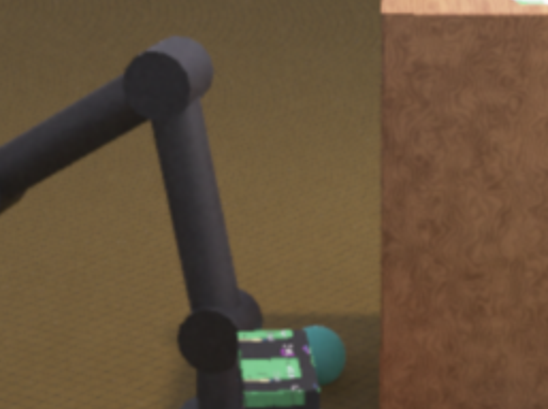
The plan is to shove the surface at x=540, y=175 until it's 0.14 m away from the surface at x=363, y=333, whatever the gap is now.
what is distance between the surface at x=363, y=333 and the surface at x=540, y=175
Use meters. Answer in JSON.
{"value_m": 0.47}

